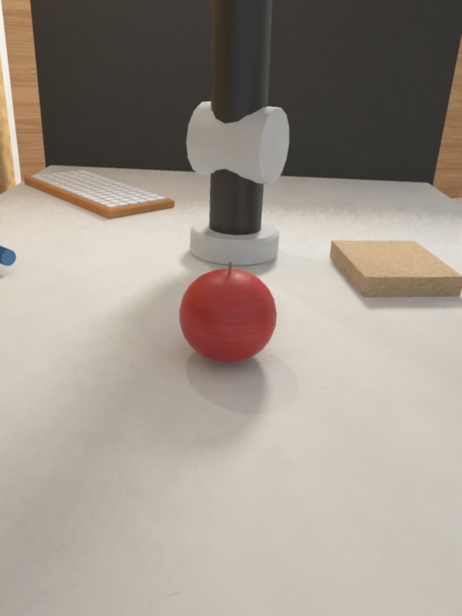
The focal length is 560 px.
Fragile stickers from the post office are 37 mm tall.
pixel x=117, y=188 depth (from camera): 1002 mm
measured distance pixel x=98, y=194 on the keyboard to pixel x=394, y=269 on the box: 540 mm
